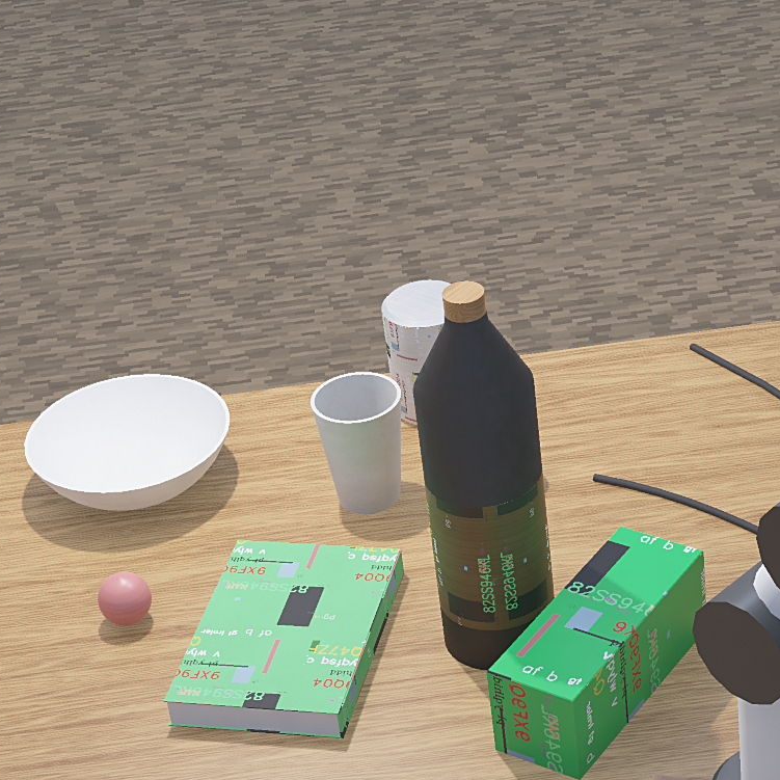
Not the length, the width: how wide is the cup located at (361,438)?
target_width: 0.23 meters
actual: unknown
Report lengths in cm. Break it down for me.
Depth ≈ 206.3 cm
Edge pixels: (322, 442), (400, 442)
Size in the image = 400 − 322 = 78 px
Focal length ≈ 2520 px
True size = depth × size in the image ÷ focal length = 206.3 × 78 ÷ 2520 = 6.4 cm
